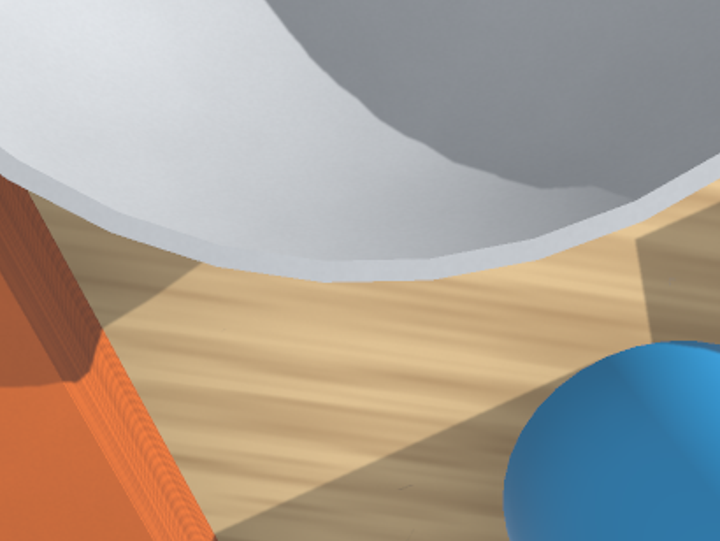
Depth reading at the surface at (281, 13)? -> 156mm.
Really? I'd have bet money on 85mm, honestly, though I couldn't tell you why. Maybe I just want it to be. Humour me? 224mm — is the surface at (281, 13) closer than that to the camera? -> Yes.
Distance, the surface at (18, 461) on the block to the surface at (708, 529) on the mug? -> 119mm.
